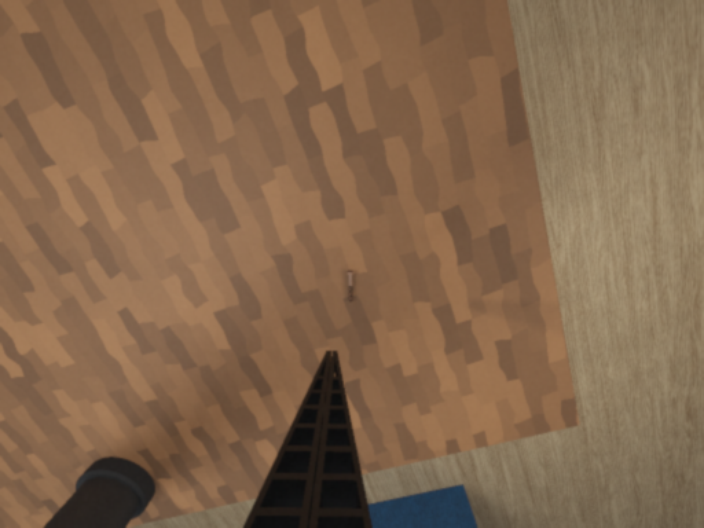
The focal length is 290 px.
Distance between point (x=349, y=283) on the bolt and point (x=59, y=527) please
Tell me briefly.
~396 mm
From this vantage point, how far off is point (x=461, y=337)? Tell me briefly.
It's roughly 299 mm from the lens.
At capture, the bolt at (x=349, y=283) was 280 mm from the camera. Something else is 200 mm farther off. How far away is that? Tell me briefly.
That would be 480 mm.
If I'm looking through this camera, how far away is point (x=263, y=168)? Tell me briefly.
The depth is 256 mm.
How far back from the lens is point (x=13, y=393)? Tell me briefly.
The camera is 344 mm from point (x=13, y=393).
